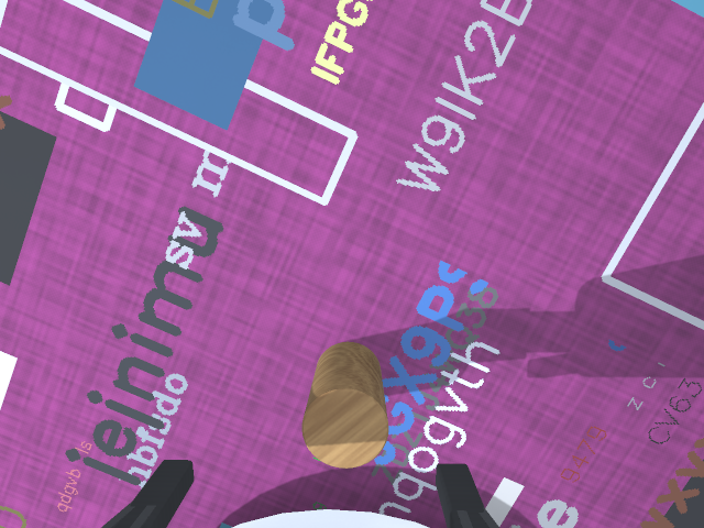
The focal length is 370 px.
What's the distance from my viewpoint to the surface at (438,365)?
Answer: 15.4 centimeters
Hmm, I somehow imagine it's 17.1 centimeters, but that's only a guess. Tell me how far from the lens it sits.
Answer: 15.4 centimeters
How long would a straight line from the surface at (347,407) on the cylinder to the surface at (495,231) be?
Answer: 8.8 centimeters
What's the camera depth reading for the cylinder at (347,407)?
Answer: 11.4 centimeters
